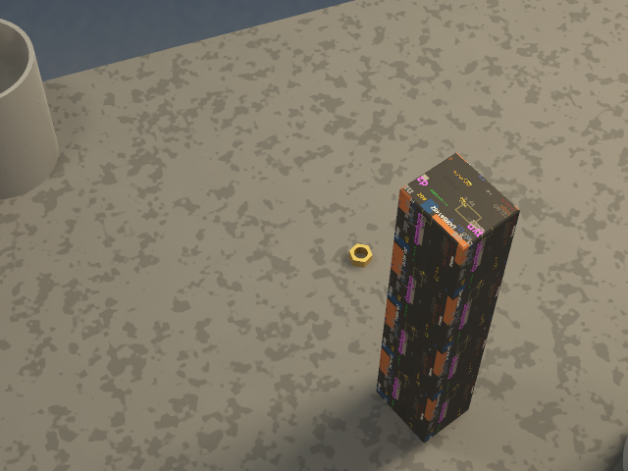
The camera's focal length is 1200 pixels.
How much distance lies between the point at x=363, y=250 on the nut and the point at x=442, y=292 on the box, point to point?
Approx. 7.8 in.
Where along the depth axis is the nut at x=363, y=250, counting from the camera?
Approx. 30.1 in.
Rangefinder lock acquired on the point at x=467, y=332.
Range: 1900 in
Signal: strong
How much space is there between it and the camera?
It looks closer to 23.9 in, so I'd double-check that 1900 in.
